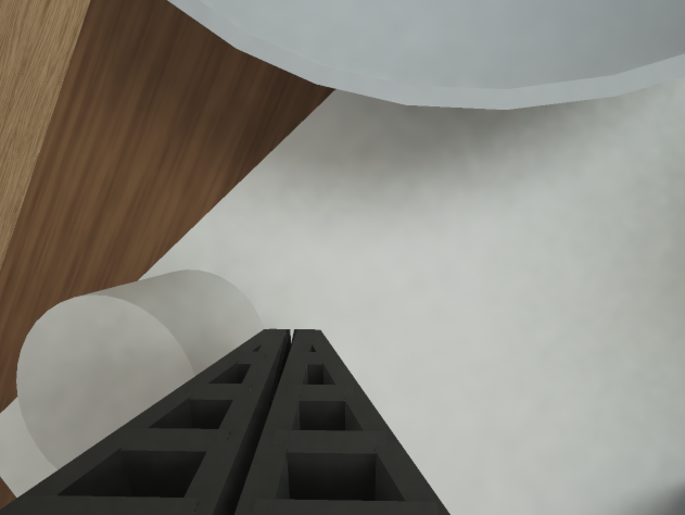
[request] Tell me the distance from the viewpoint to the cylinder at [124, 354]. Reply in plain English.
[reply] Looks like 105mm.
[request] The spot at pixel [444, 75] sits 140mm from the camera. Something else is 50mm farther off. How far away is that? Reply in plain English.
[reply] That would be 190mm.
